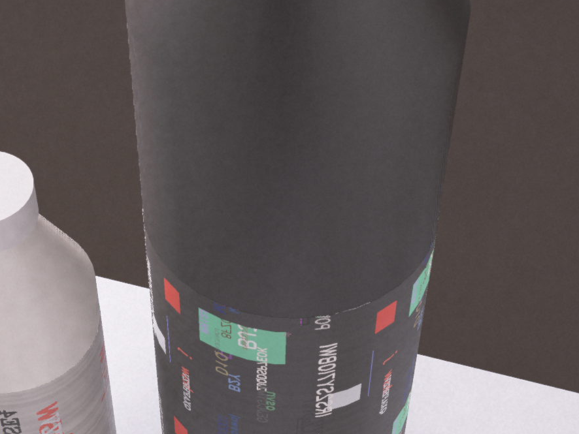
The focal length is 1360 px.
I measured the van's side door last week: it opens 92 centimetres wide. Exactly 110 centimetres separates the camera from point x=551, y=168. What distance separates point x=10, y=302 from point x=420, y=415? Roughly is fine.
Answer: 22 centimetres.
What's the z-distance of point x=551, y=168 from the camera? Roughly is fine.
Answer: 110 centimetres.
